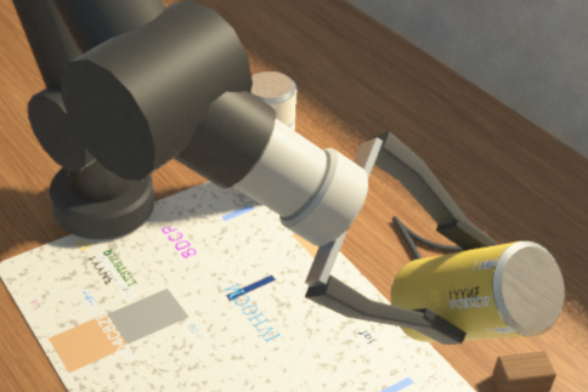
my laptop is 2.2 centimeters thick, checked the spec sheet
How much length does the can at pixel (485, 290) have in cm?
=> roughly 13 centimeters
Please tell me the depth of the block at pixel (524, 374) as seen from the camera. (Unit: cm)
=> roughly 79.8 centimeters
